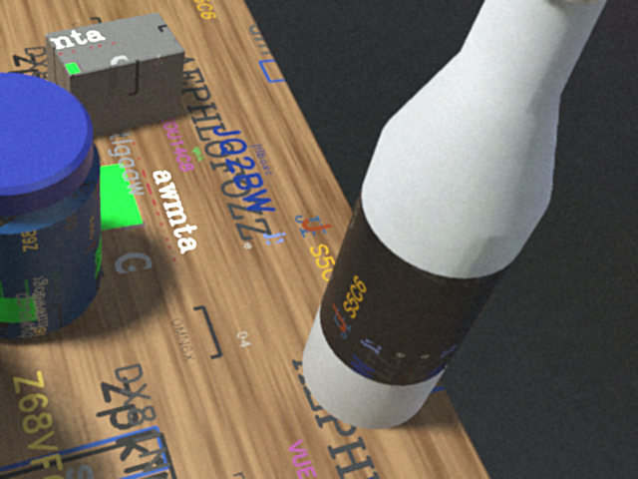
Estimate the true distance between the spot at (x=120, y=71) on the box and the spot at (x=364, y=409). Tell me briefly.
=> 20.3 centimeters or so.
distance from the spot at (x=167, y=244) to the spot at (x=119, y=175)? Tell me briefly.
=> About 5 centimeters.
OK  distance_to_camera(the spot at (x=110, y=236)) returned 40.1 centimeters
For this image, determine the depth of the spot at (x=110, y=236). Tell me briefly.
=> It's 40.1 centimeters away.
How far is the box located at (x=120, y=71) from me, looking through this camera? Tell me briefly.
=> It's 41.1 centimeters away.
